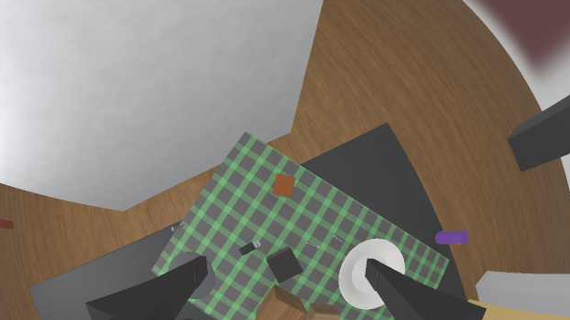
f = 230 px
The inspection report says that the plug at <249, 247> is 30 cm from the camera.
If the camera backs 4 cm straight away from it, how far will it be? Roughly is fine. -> 34 cm.
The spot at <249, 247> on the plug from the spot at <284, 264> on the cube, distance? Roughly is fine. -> 6 cm.
